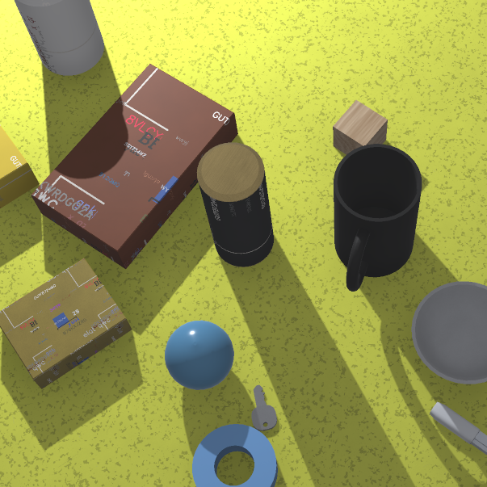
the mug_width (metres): 0.07
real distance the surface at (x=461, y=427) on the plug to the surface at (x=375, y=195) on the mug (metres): 0.22
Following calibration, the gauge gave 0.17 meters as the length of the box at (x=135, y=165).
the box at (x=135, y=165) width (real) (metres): 0.1
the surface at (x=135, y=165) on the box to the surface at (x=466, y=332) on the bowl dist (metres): 0.32
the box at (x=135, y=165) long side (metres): 0.17
